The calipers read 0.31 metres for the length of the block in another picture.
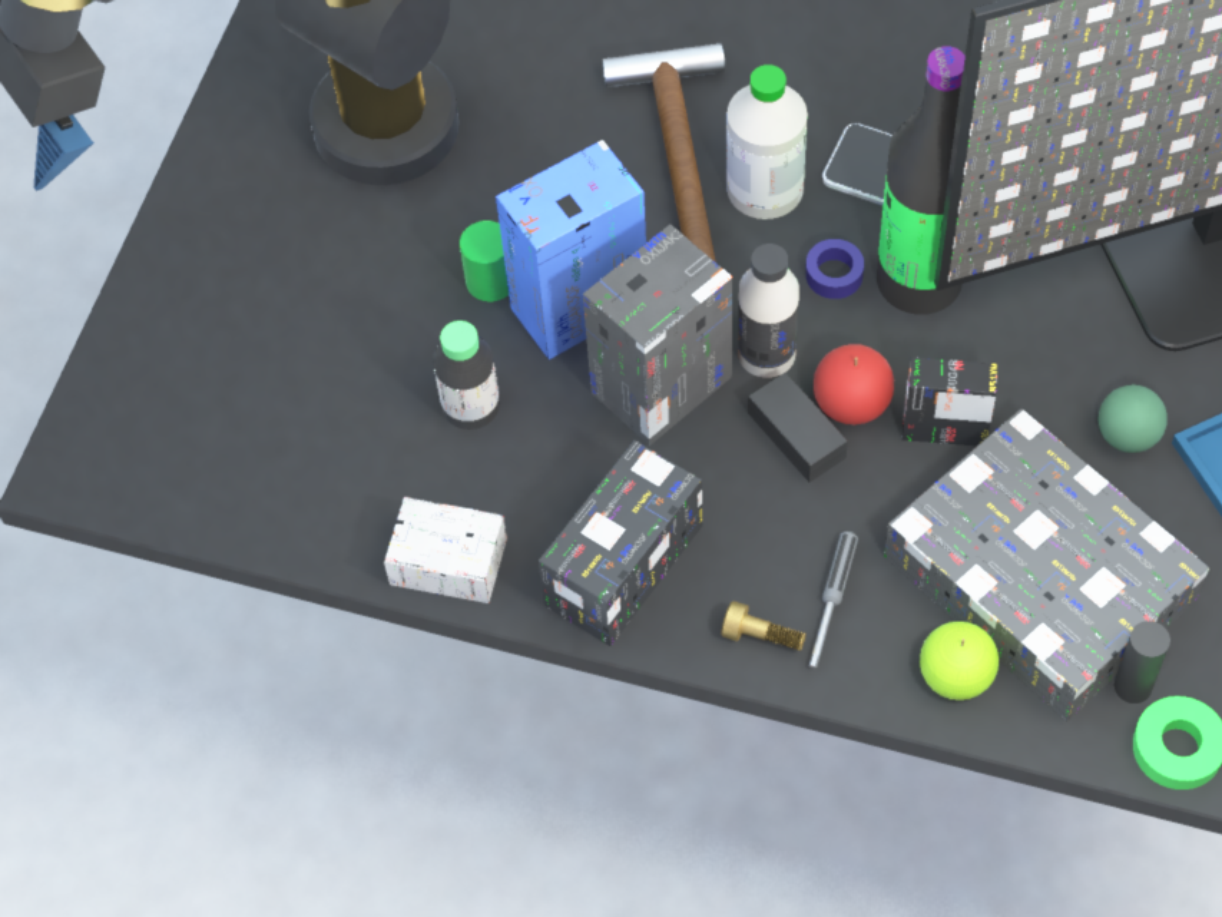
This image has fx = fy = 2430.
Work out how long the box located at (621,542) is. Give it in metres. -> Around 0.15 metres.
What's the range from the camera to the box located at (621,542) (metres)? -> Around 1.93 metres.
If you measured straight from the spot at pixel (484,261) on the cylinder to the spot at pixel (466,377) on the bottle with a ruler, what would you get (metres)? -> Around 0.13 metres.
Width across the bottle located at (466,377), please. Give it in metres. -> Around 0.05 metres.
